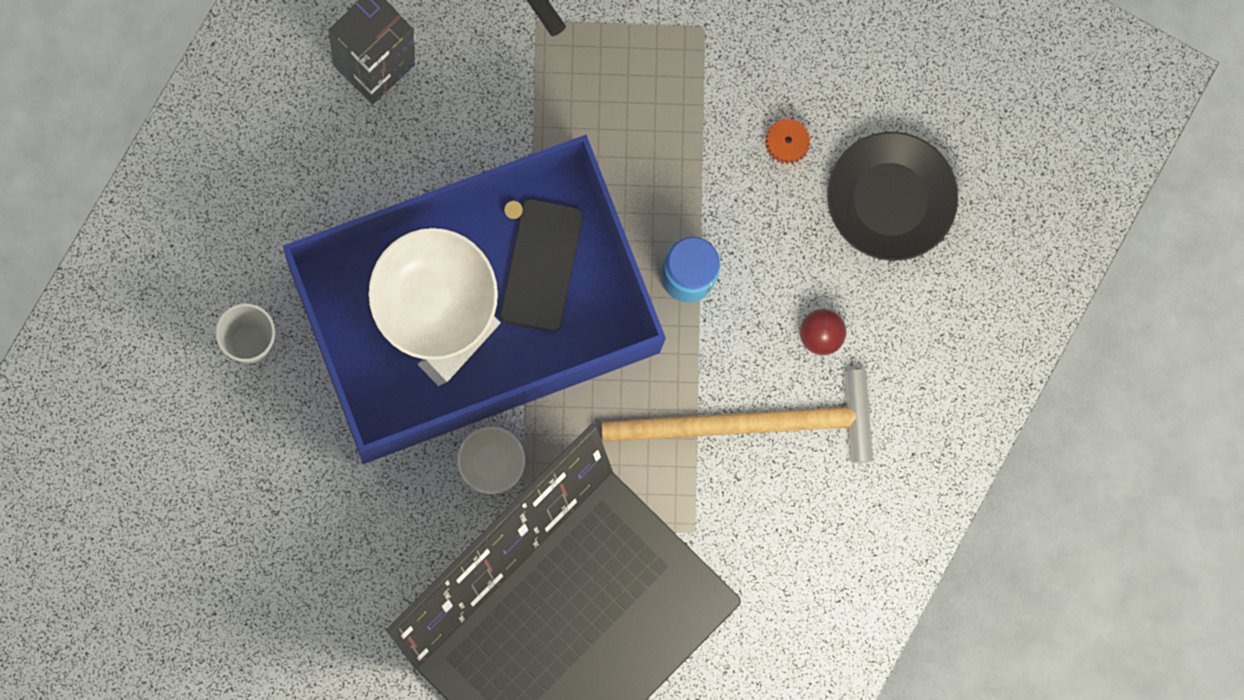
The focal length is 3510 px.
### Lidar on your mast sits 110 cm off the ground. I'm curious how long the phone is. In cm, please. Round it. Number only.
15

